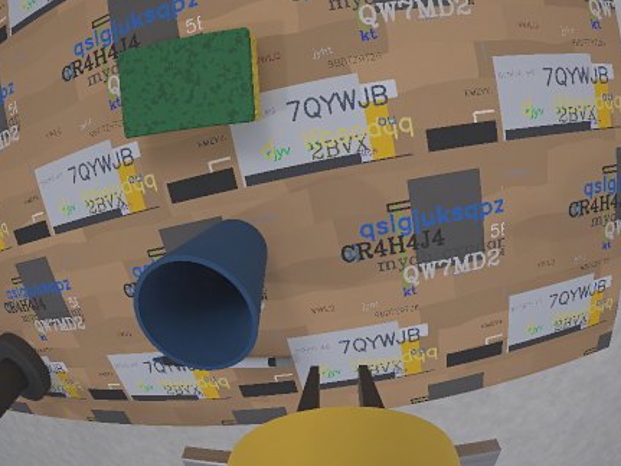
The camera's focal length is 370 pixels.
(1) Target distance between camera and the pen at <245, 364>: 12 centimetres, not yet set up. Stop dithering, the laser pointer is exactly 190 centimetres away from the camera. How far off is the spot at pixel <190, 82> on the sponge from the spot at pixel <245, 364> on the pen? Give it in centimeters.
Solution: About 22.1 centimetres.
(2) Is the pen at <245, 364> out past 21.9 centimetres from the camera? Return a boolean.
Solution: True
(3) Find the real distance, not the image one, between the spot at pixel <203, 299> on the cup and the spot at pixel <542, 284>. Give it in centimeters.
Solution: About 27 centimetres.
